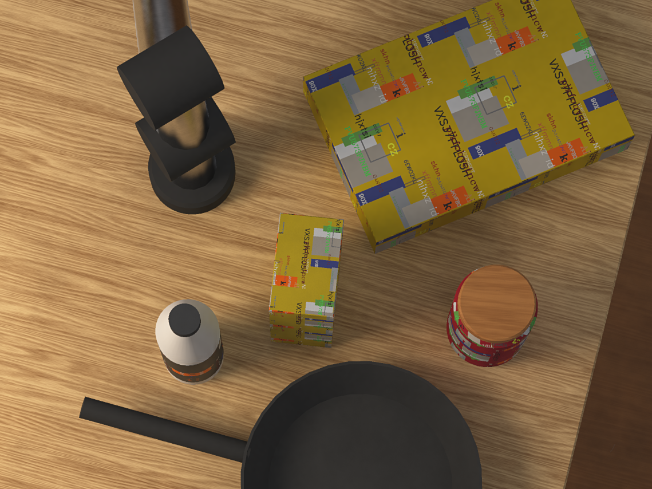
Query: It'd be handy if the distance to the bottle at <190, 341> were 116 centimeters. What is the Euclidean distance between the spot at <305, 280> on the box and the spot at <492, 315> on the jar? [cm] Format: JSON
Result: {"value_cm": 18}
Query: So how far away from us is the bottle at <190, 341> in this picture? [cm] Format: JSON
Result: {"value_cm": 215}
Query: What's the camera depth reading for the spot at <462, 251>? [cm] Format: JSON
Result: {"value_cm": 234}
